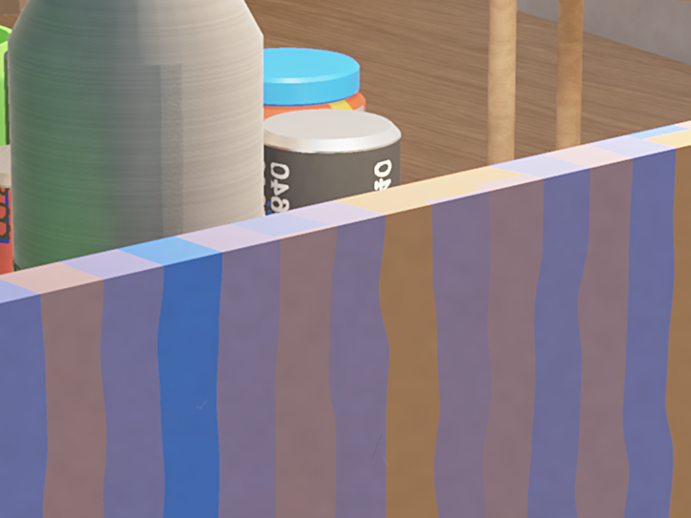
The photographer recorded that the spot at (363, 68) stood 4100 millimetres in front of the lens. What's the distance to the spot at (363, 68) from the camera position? 4100 millimetres
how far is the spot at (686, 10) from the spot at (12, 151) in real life approx. 3221 millimetres
